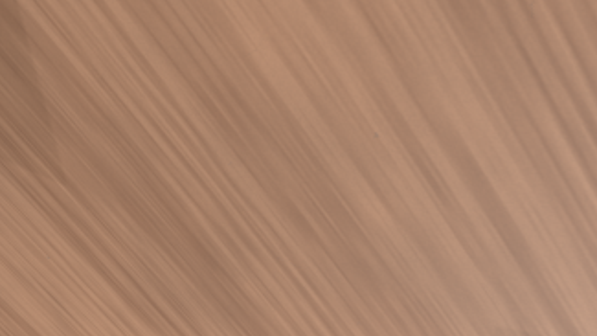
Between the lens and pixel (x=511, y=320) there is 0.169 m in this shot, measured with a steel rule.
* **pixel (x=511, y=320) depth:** 0.169 m.
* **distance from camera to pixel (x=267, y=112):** 0.168 m.
